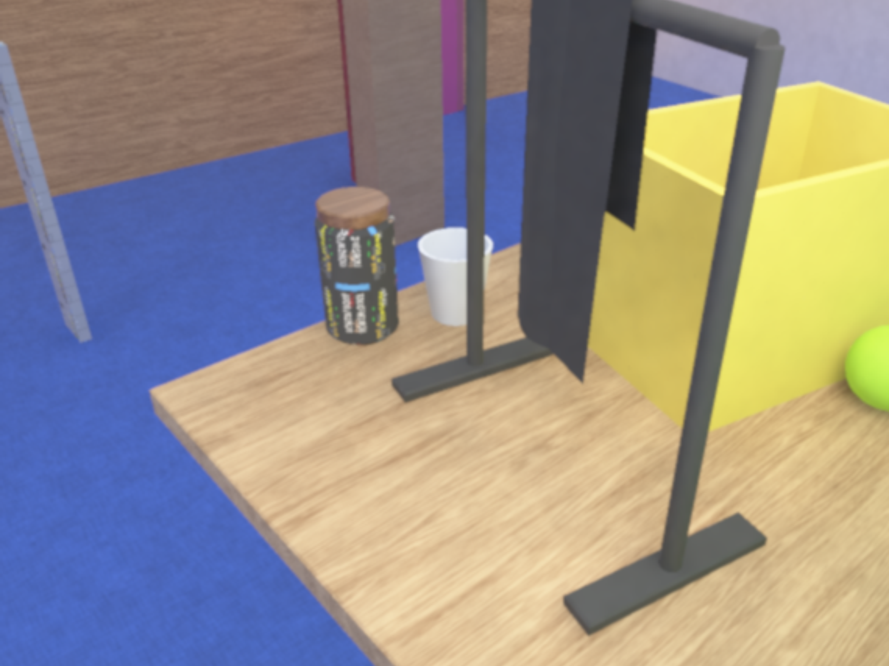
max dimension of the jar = 15 cm.
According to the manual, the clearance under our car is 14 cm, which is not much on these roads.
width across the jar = 7 cm.
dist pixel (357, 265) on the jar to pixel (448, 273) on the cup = 9 cm.
